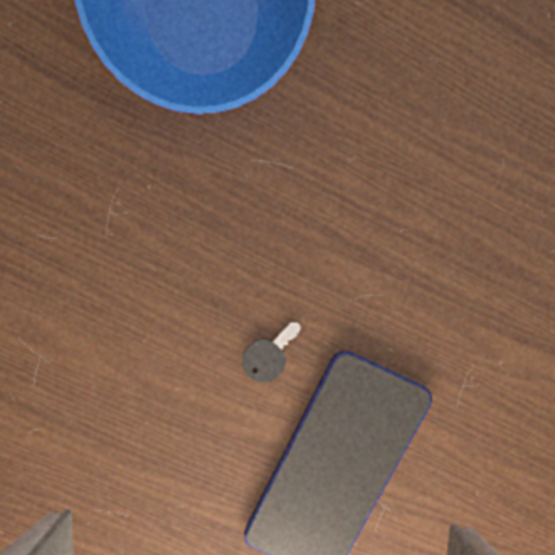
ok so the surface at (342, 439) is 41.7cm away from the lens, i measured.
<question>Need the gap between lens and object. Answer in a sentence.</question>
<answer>That's 41.7cm.</answer>
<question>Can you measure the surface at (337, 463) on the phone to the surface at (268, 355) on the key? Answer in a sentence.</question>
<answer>It comes to 11.3cm.</answer>
